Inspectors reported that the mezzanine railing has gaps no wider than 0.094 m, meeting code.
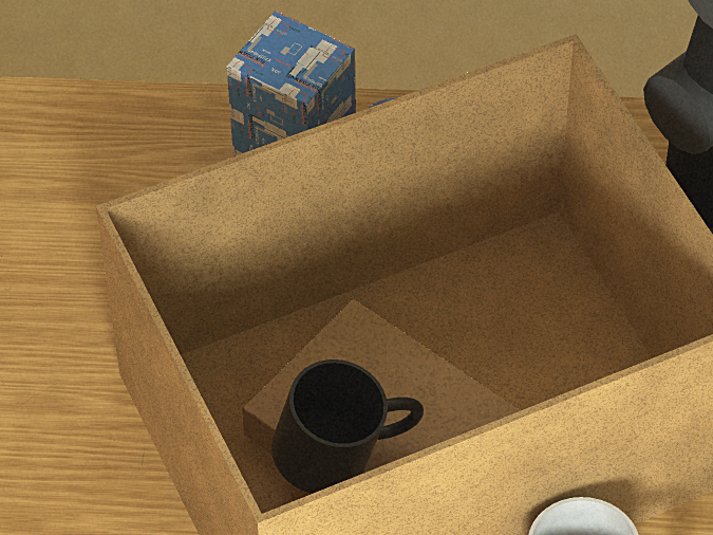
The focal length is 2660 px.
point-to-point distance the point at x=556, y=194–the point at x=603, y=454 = 0.33 m
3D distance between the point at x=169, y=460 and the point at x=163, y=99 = 0.39 m
